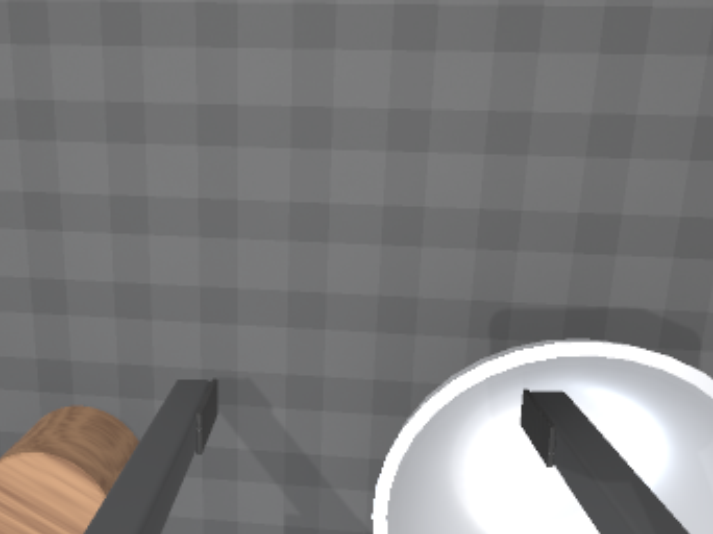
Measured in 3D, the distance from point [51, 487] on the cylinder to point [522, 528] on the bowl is 12 cm.
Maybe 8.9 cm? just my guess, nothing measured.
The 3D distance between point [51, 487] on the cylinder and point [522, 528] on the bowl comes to 12 cm.
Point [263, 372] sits 15.4 cm from the camera.
